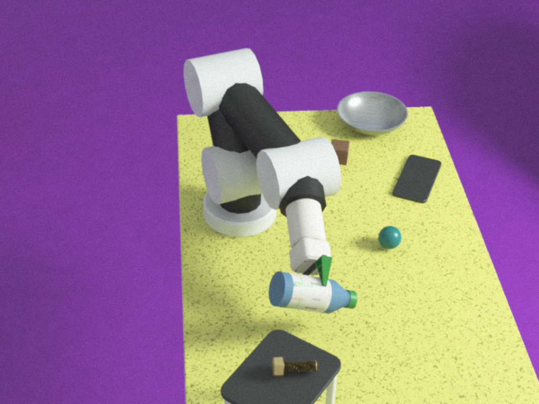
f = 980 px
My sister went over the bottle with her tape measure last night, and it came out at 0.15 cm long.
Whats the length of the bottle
0.15 cm can't be right. It looks like about 0.15 metres.
